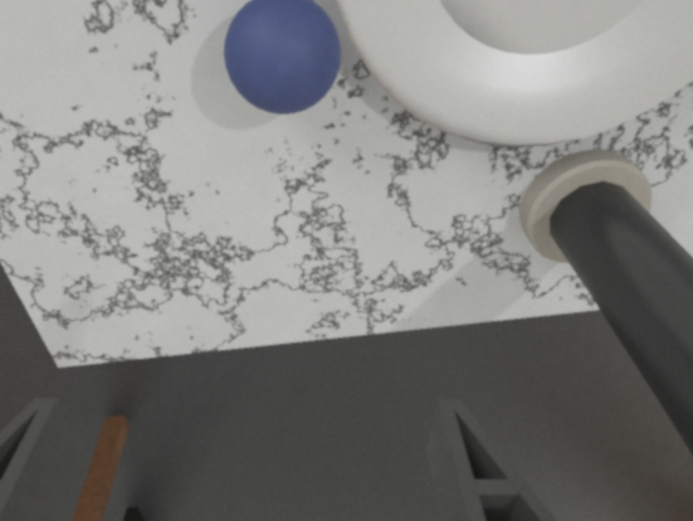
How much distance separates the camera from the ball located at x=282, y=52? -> About 27.5 centimetres from the camera.
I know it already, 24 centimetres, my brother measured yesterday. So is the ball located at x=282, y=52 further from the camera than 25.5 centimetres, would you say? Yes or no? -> No
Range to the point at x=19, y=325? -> Depth: 128.6 centimetres.
